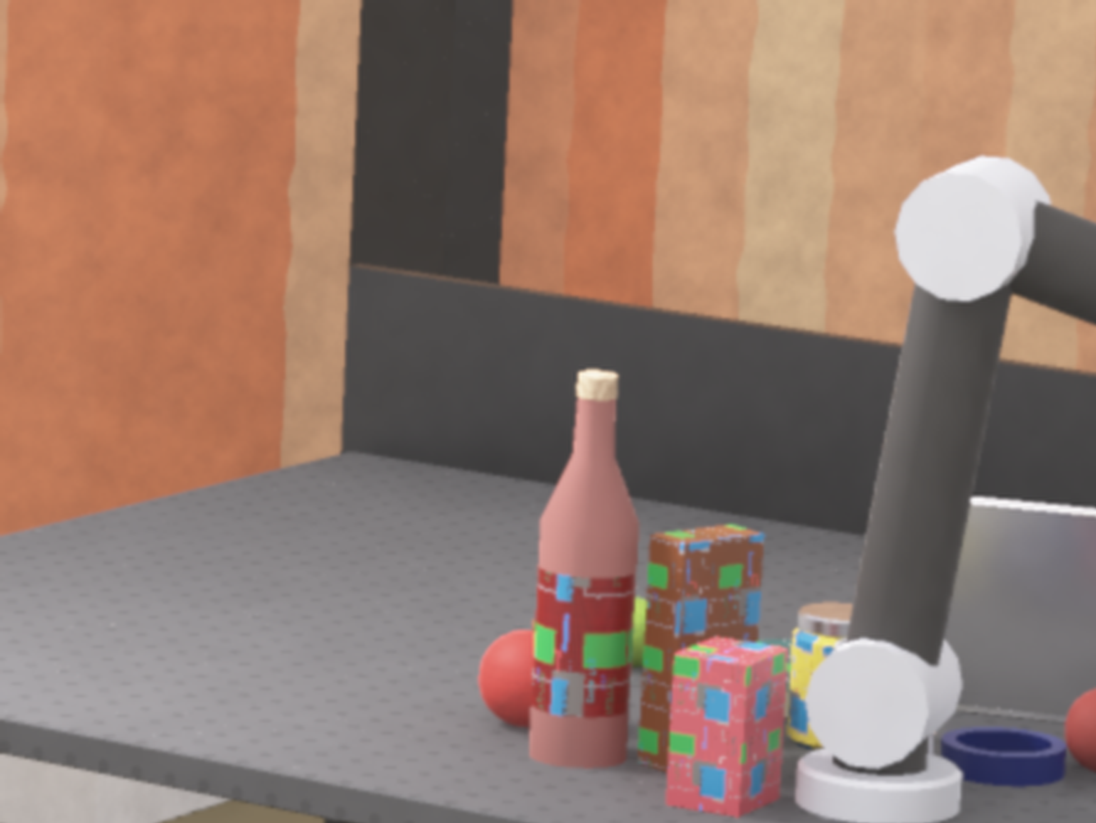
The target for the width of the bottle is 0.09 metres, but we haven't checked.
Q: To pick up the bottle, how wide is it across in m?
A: 0.07 metres
